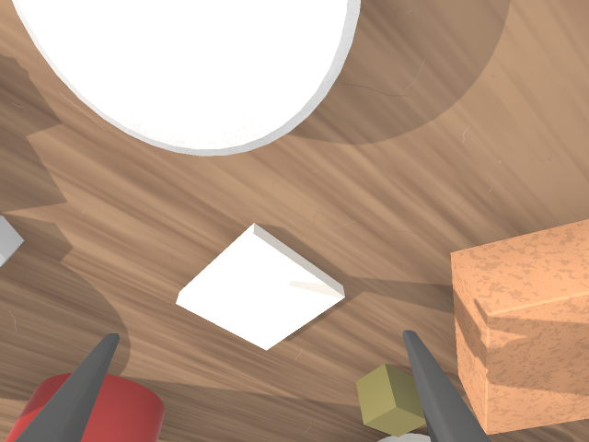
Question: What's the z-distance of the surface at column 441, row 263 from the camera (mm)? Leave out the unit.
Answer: 181

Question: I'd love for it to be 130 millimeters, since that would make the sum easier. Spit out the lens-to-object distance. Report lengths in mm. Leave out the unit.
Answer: 181

